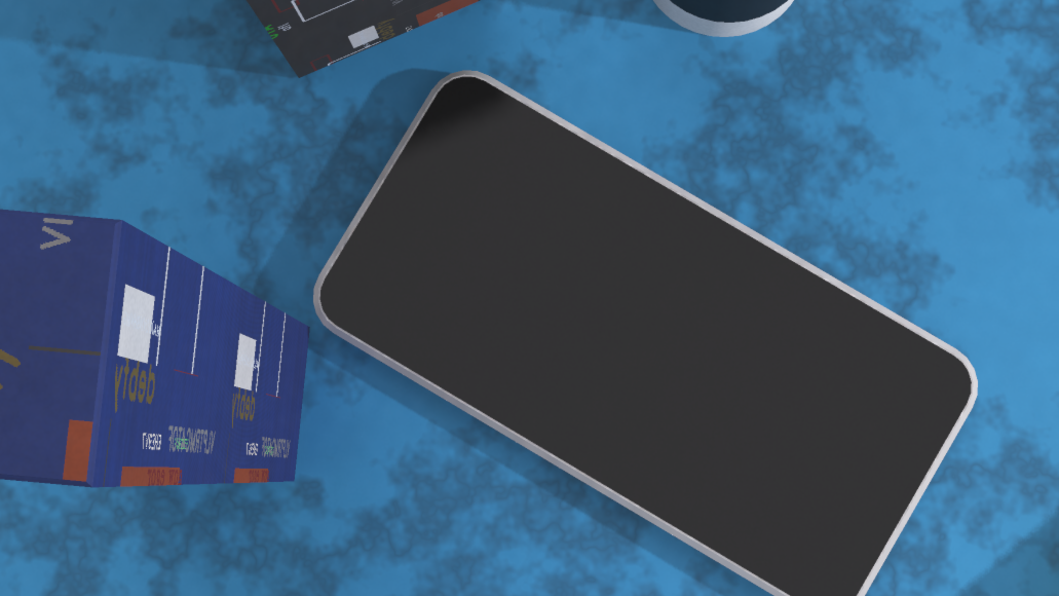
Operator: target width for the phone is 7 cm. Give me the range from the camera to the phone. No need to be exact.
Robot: Somewhere near 44 cm.
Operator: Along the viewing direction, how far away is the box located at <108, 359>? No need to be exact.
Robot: Estimated at 26 cm.
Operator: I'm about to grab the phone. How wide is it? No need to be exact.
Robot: Something like 8 cm.
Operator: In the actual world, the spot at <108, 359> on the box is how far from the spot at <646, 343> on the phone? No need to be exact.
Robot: I'd say 20 cm.
